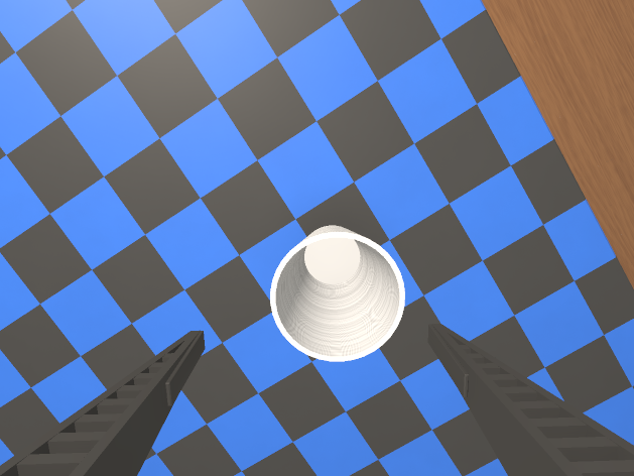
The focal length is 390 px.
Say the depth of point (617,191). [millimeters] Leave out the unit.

1063

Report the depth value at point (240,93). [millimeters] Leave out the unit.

304

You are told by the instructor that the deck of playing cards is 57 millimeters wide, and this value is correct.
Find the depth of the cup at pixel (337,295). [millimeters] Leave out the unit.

300

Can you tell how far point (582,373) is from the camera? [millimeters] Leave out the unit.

338

